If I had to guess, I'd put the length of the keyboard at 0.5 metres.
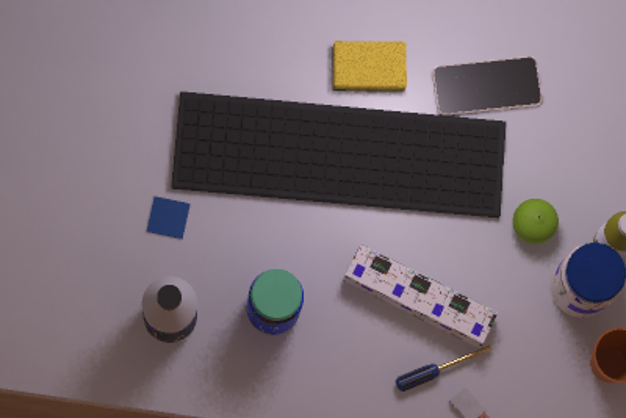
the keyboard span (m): 0.4
